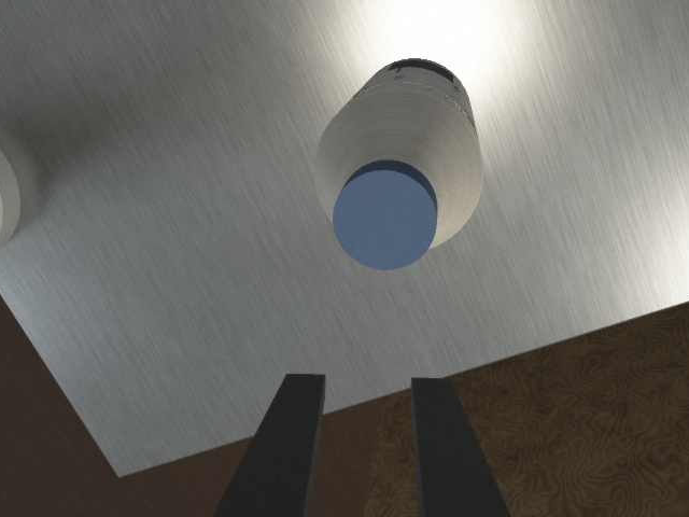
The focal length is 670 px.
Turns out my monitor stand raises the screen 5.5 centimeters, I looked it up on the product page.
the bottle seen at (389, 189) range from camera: 18.8 centimeters
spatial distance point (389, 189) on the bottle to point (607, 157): 20.6 centimeters
